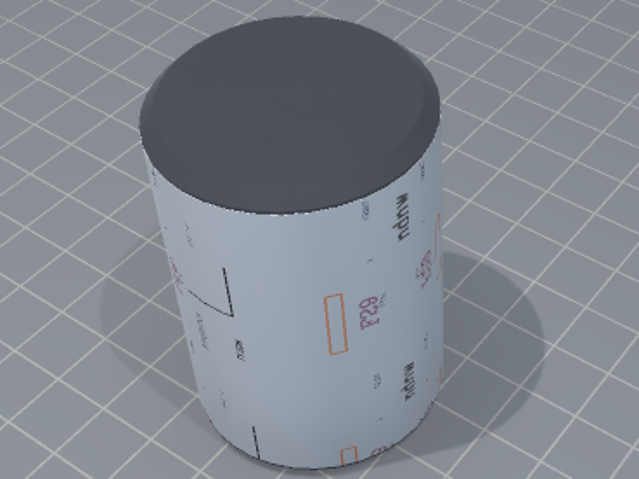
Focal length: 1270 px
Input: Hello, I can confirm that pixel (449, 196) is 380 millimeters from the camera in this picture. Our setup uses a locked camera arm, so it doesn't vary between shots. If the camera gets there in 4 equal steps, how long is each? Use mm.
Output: 95 millimeters
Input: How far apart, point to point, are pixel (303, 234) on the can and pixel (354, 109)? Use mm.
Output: about 30 millimeters
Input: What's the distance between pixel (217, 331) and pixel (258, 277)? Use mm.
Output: about 26 millimeters
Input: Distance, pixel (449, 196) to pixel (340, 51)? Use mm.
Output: about 111 millimeters
